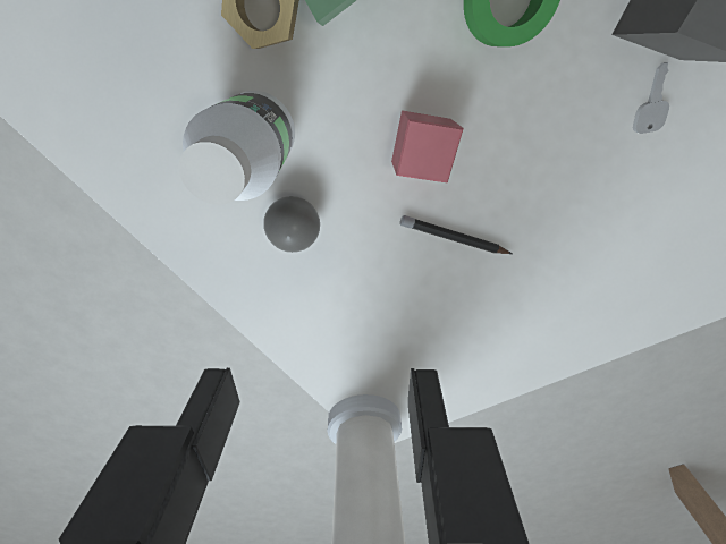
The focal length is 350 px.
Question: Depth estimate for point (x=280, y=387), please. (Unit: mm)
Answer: 1386 millimetres

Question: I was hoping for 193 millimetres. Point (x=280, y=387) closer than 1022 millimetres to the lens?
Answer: No

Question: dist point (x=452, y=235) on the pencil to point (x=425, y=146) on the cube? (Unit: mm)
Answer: 90 millimetres

